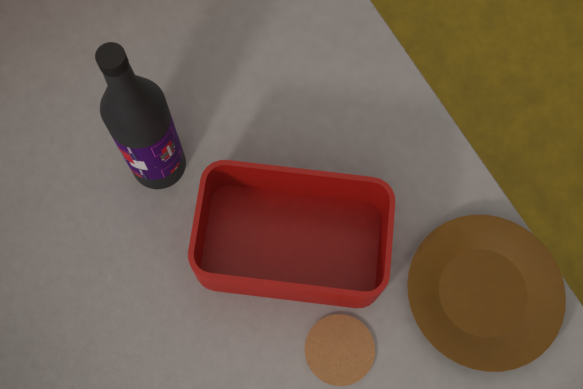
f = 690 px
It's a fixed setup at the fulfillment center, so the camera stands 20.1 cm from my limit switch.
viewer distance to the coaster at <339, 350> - 88.6 cm
